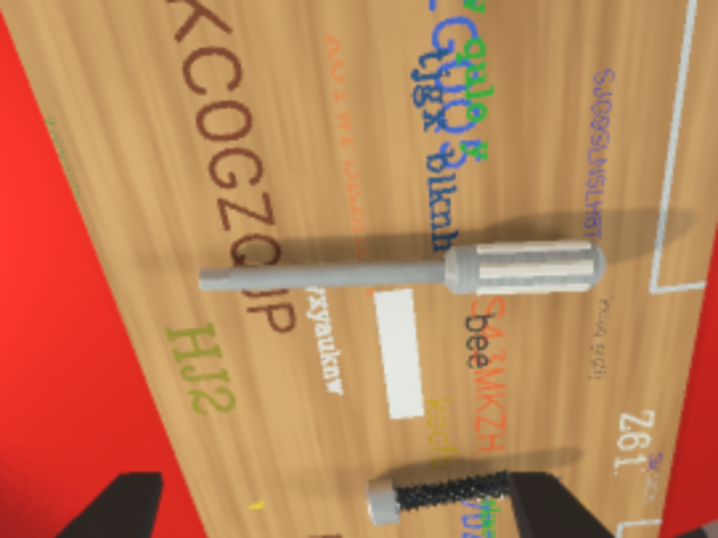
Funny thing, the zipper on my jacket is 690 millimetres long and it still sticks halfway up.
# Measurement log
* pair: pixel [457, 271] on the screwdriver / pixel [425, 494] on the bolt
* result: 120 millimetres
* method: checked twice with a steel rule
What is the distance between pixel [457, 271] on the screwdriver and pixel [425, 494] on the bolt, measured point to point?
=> No need to estimate: it's 120 millimetres.
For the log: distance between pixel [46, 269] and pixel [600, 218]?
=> 214 millimetres
